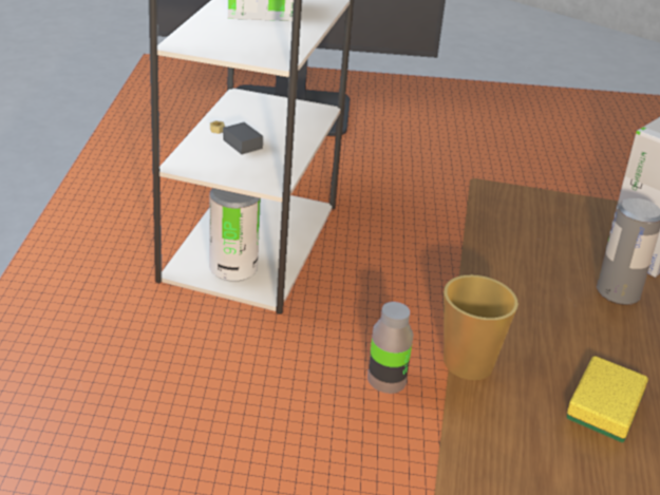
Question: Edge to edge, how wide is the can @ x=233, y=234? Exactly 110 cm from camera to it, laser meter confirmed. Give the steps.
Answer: Depth = 110.0 cm, as given
Endpoints: (209, 234), (258, 234)
Span in pixels = 258 - 209 = 49 px
Focal length ≈ 890 px
Actual span = depth * span in pixels / focal length = 110.0 * 49 / 890 = 6.1 cm
